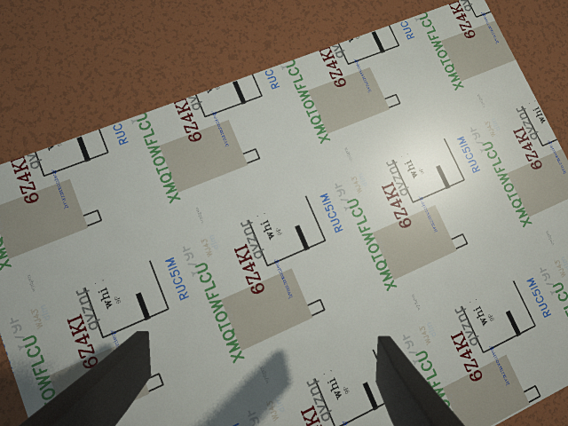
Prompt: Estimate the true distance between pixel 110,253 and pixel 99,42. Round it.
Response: Around 0.11 meters

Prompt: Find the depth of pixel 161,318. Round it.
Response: Around 0.15 meters

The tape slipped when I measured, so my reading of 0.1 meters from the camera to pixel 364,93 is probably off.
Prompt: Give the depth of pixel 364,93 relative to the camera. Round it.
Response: Around 0.17 meters

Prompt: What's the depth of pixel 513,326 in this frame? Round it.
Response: Around 0.16 meters

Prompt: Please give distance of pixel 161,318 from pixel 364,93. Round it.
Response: Around 0.15 meters

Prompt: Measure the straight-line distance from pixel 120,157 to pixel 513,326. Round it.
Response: Around 0.22 meters

